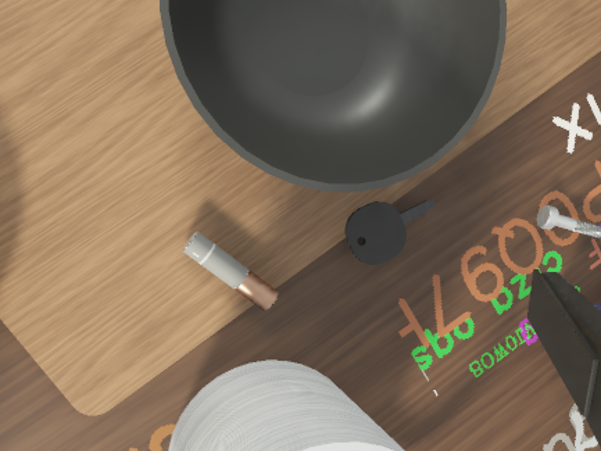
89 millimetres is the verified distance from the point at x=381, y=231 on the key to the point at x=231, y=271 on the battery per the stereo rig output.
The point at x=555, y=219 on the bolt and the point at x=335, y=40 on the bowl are 168 millimetres apart.
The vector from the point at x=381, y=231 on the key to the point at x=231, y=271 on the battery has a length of 89 millimetres.
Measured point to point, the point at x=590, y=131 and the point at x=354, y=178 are 183 millimetres apart.
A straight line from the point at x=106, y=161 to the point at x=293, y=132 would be 96 millimetres long.
